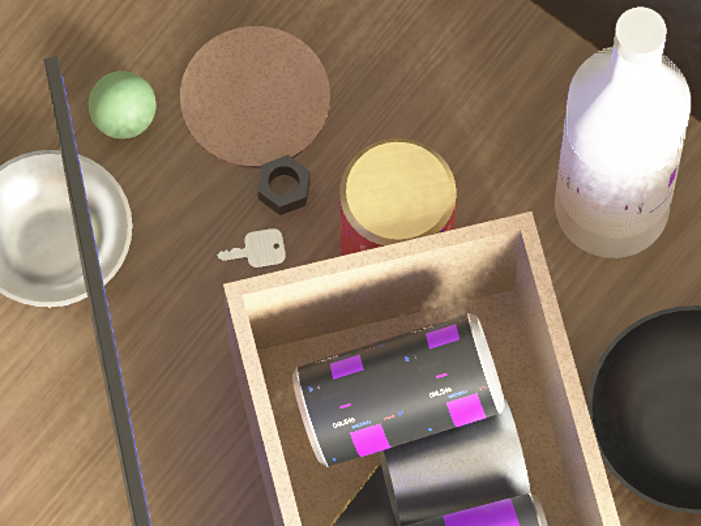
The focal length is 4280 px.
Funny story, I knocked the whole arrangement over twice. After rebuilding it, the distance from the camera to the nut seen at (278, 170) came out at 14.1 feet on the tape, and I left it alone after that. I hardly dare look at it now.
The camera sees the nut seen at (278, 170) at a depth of 14.1 feet.
